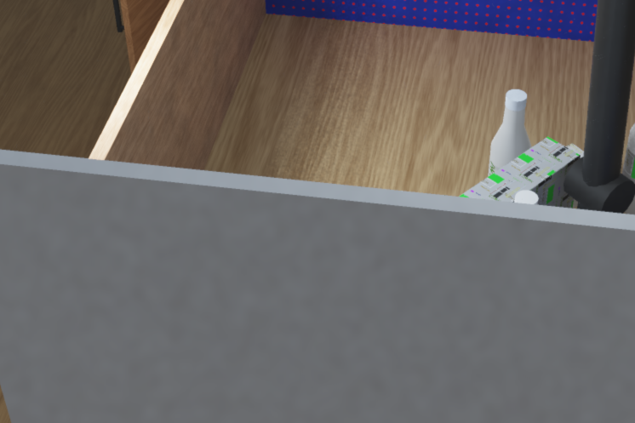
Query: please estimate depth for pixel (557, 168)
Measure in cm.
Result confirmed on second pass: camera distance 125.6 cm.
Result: 125.6 cm
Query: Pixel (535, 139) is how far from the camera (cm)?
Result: about 151.8 cm
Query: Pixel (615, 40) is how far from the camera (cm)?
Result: about 108.6 cm
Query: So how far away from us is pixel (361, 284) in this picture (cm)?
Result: about 82.9 cm
